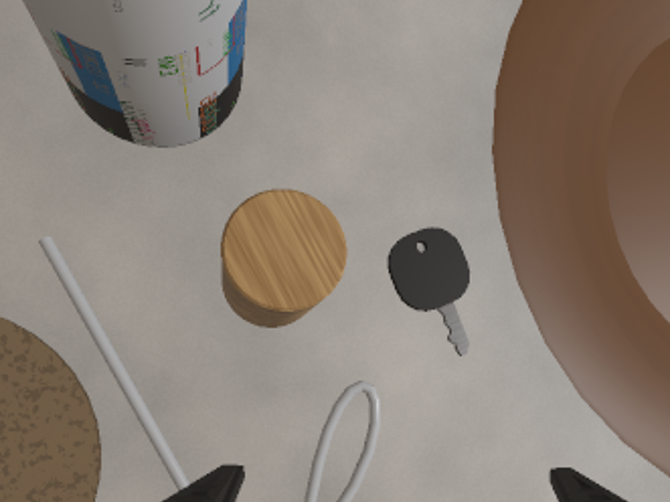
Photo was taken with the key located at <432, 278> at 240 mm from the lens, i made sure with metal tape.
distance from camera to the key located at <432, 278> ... 240 mm.
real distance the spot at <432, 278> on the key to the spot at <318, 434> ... 74 mm.
